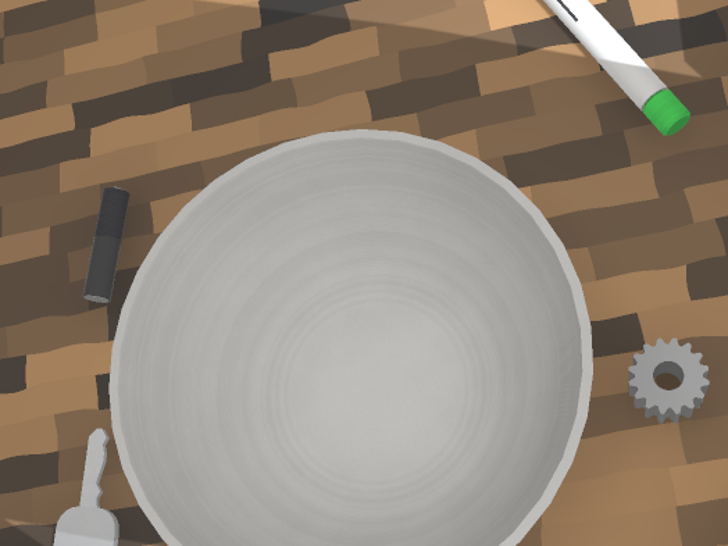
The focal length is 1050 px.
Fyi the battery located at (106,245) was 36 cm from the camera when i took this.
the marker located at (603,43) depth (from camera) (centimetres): 33.6
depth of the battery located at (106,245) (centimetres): 36
